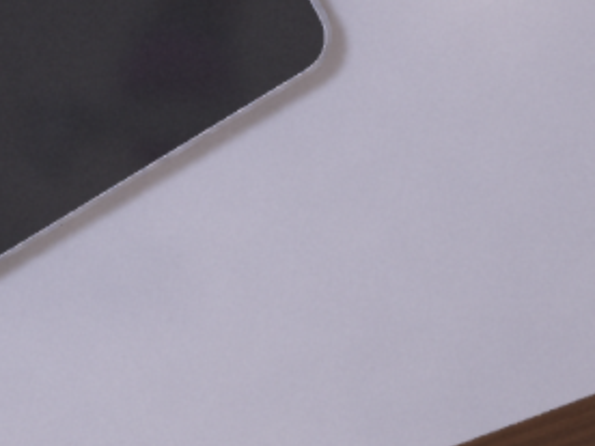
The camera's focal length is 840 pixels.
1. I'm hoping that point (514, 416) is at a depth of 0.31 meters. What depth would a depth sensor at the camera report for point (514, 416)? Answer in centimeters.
27 centimeters
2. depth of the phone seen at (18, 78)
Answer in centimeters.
20.8 centimeters
